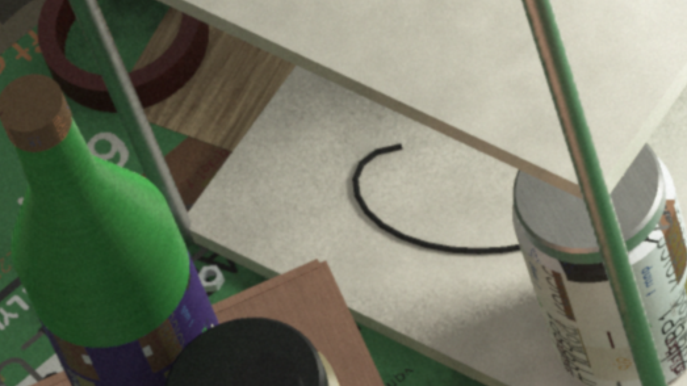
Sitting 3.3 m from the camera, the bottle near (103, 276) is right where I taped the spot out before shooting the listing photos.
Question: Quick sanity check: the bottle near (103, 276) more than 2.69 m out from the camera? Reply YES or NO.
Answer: YES

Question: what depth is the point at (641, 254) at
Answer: 3.85 m

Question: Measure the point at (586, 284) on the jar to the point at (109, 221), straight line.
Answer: 0.65 m

